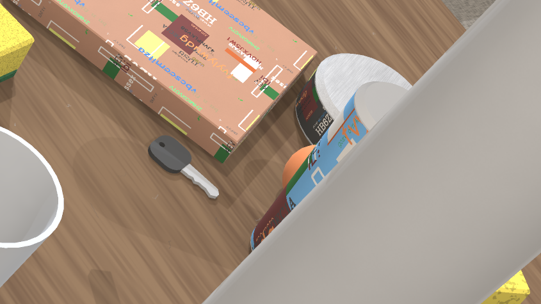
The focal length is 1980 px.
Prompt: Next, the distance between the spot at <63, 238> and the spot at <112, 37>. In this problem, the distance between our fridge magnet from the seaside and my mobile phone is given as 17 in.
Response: 6.2 in.

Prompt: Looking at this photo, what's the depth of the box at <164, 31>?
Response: 48.5 in.

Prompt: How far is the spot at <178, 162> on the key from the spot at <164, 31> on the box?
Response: 3.7 in.

